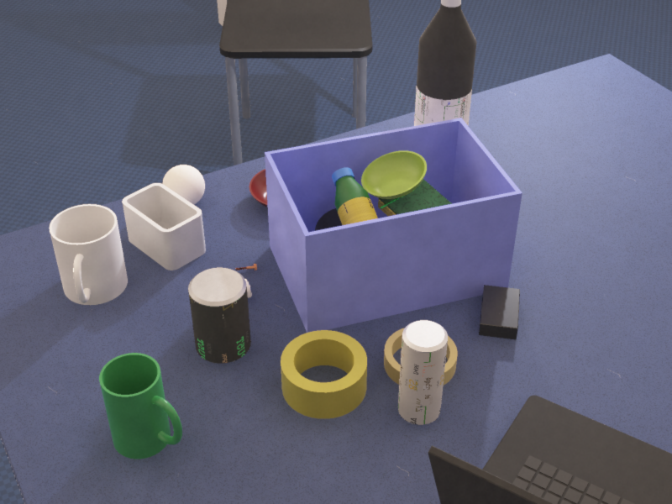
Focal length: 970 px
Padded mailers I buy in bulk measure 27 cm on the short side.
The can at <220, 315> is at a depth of 121.3 cm.
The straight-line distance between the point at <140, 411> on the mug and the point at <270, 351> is 23.8 cm.
